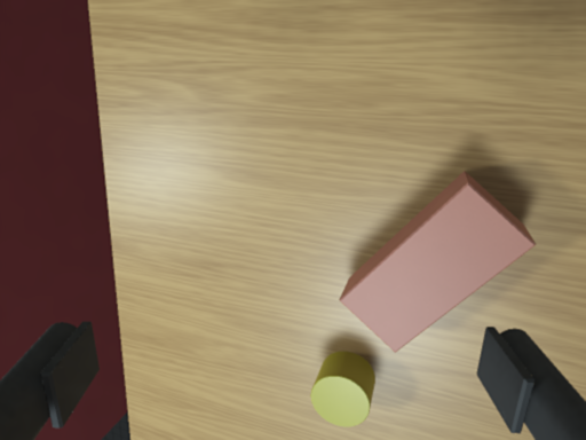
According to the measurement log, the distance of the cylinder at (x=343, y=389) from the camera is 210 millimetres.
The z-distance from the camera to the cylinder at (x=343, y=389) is 210 millimetres.
